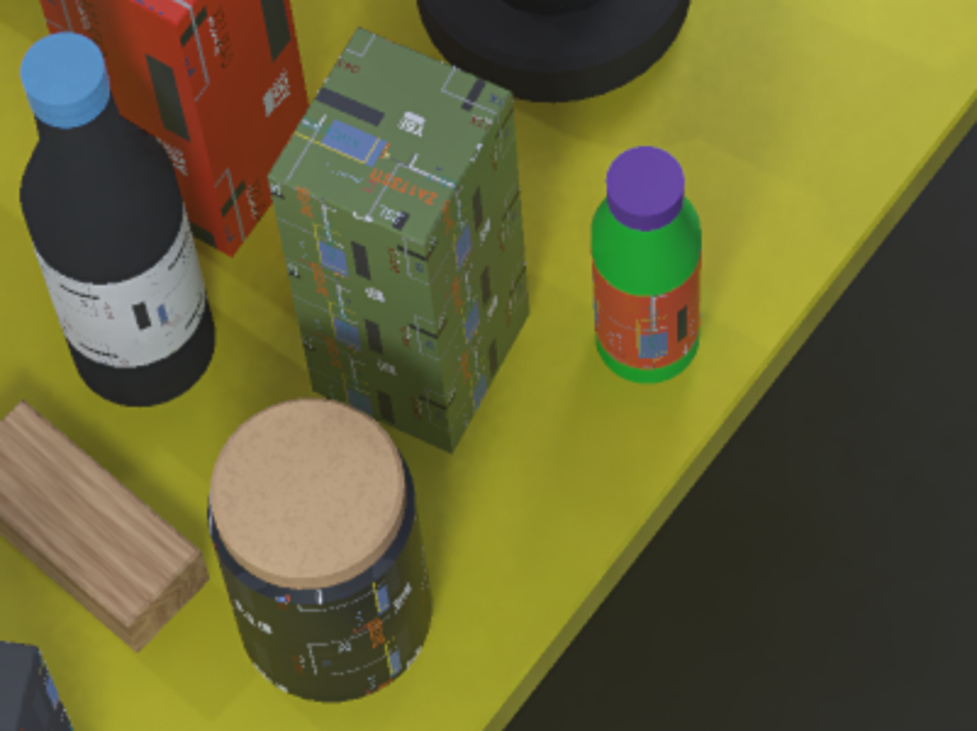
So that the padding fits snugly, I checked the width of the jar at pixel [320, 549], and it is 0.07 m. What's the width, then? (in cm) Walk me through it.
True size = 7.0 cm (your figure)
There's nothing to calculate: the width is 7.0 cm.
